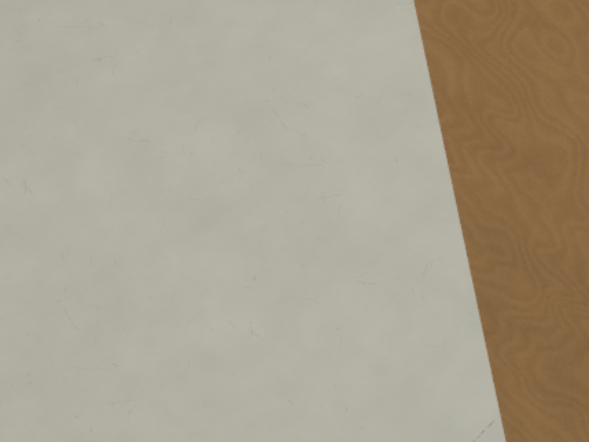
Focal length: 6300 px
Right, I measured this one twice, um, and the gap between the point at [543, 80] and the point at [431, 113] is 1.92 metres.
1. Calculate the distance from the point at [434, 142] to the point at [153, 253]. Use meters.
About 0.27 metres
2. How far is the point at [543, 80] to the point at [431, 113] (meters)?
1.92 metres
